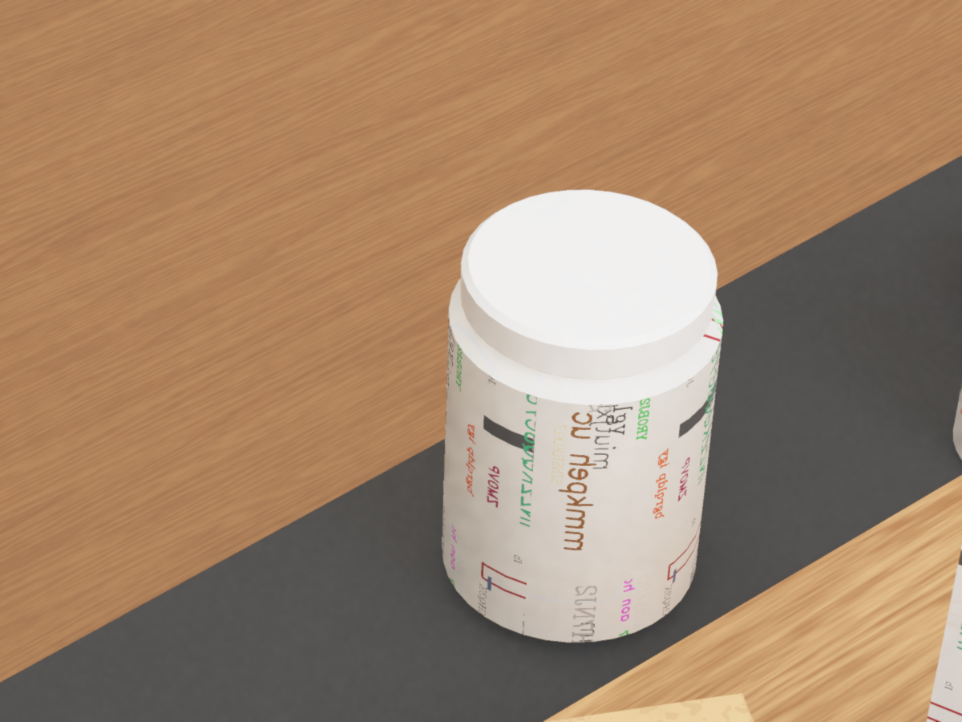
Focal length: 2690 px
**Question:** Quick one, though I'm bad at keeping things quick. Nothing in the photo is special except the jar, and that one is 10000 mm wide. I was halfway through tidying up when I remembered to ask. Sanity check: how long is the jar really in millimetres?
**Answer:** 141 mm

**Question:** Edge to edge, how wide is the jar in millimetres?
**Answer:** That 10000 mm doesn't fit this picture. I'd estimate 81 mm.

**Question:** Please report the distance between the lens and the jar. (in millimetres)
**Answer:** 782 mm

